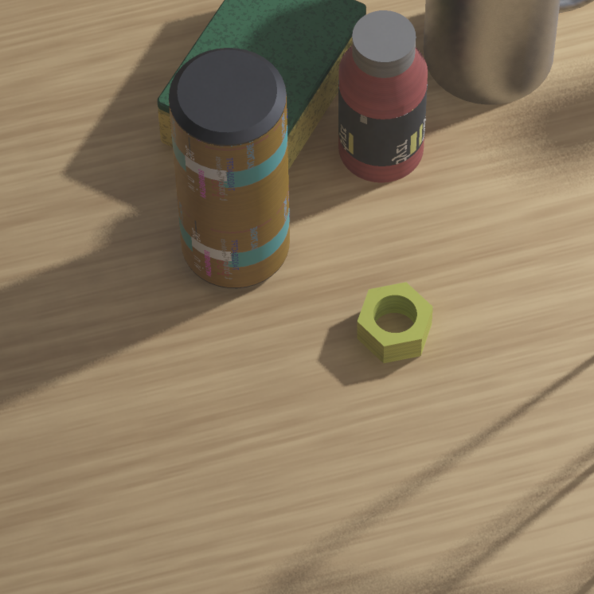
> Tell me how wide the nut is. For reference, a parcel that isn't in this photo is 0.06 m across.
0.03 m
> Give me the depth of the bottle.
1.36 m
